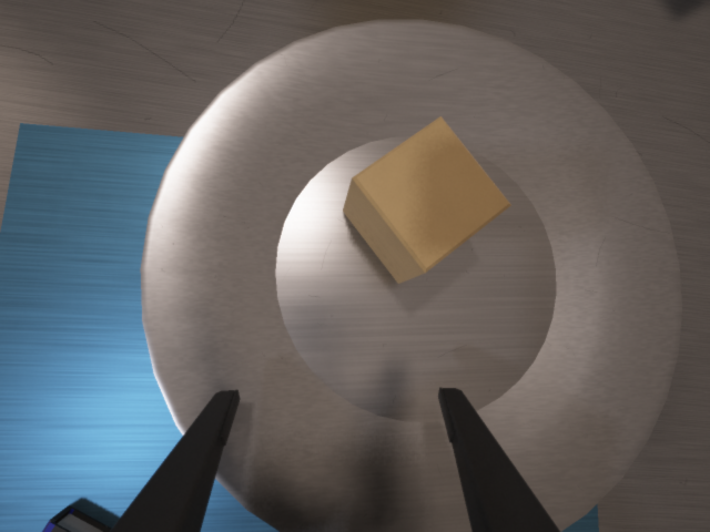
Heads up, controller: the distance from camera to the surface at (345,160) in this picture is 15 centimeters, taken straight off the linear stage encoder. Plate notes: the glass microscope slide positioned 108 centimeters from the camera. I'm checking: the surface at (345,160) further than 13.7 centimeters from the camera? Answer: Yep.
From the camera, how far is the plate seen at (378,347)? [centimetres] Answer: Approx. 14.1 centimeters.
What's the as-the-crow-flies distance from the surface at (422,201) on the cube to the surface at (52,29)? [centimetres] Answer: Approx. 16.6 centimeters.
